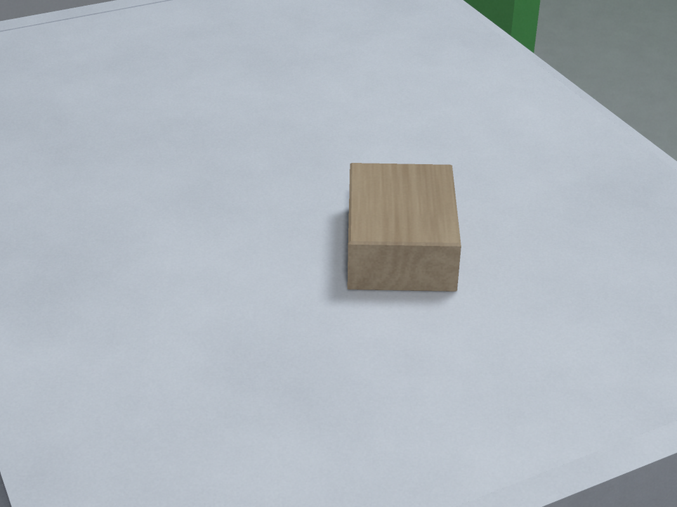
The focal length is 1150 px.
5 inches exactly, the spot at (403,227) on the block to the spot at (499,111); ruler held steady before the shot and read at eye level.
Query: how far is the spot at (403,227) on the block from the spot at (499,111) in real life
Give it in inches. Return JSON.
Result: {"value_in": 5}
